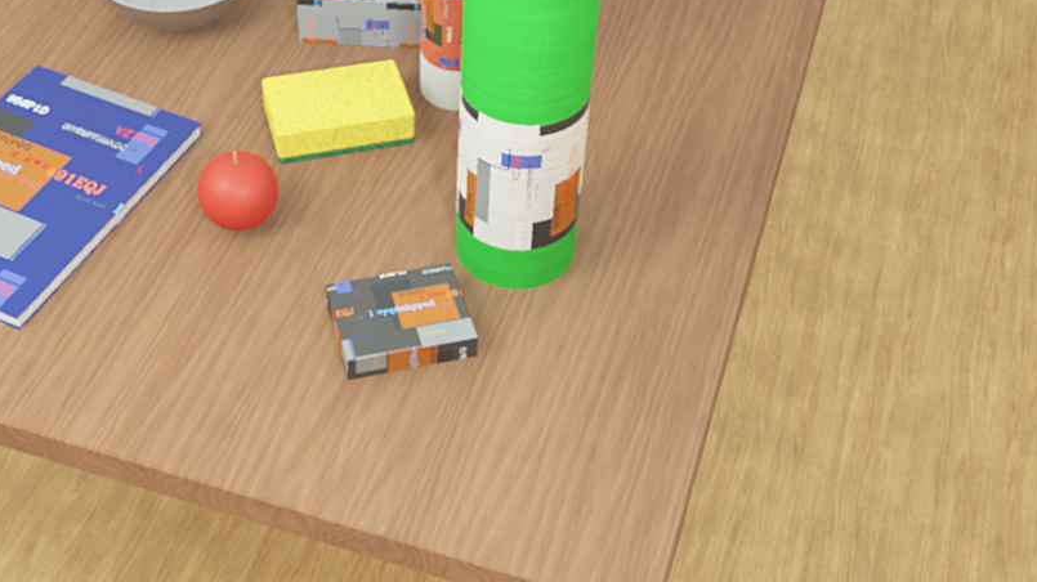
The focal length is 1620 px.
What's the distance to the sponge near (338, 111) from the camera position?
The sponge near (338, 111) sits 126 cm from the camera.
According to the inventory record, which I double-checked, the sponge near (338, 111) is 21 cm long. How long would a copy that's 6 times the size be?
That comes to 126 cm.
